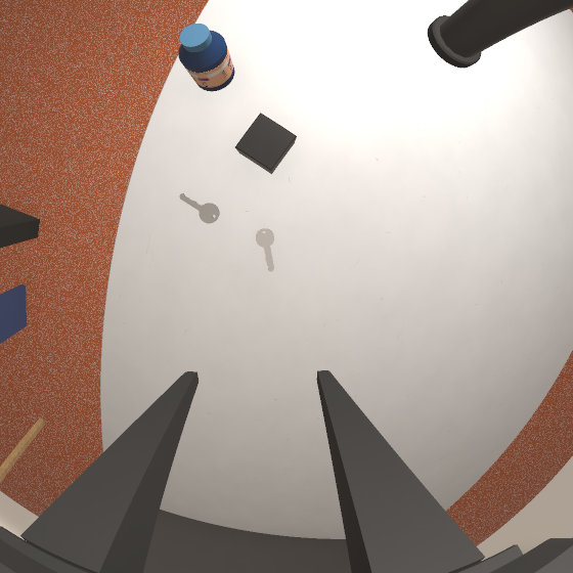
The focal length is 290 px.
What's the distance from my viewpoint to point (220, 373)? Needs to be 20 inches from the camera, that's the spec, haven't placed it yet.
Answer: 16.8 inches
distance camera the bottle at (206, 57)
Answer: 8.8 inches
